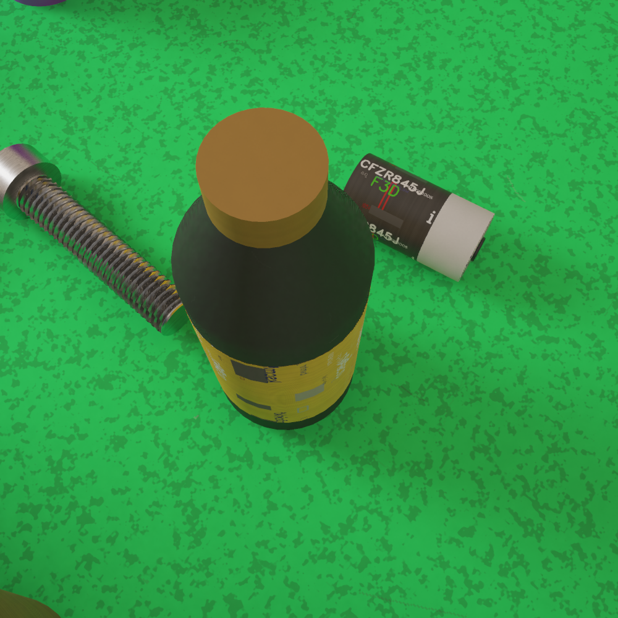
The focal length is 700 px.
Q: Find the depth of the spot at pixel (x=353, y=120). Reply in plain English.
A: 34.8 centimeters from the camera.
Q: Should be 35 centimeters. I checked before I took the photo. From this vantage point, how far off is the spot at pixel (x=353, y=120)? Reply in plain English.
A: That's 35 centimeters.
